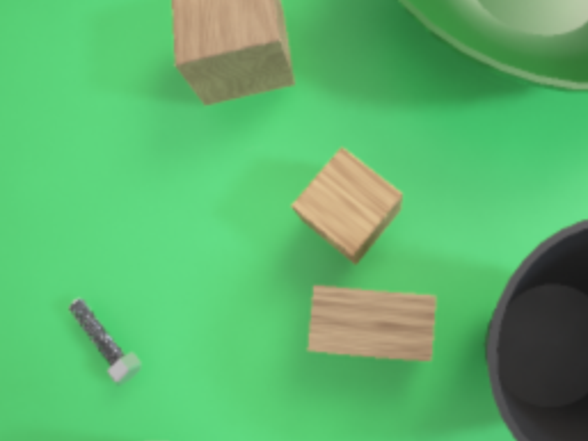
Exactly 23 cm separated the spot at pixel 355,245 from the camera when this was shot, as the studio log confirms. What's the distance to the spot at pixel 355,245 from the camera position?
23 cm.

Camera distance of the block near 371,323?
22.7 cm.

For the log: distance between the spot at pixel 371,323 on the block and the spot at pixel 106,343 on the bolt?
12.9 cm.

